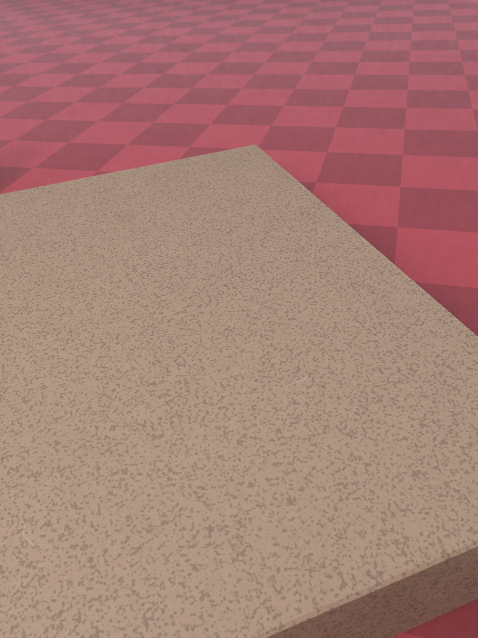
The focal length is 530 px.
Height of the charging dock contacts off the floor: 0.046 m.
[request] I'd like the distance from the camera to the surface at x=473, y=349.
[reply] Approximately 0.162 m
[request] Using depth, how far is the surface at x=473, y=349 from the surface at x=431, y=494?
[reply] Approximately 0.056 m
